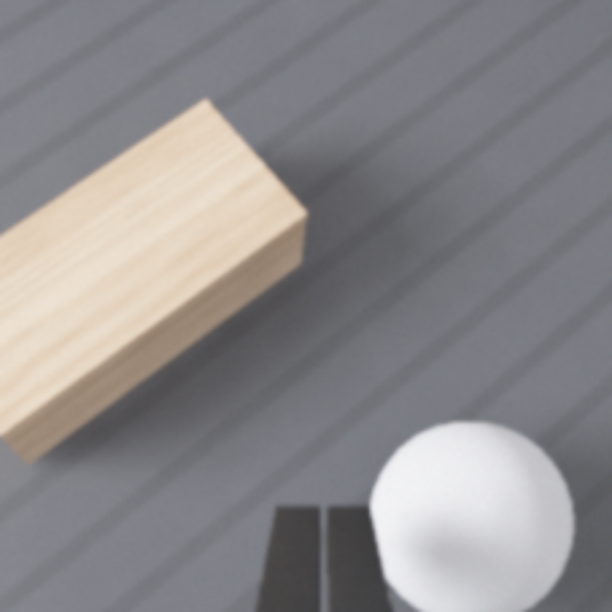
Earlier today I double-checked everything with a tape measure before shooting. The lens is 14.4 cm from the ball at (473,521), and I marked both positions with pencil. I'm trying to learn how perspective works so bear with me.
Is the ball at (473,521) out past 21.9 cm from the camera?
No.

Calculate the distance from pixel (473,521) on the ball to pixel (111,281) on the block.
A straight line from pixel (473,521) on the ball to pixel (111,281) on the block would be 7.2 cm long.

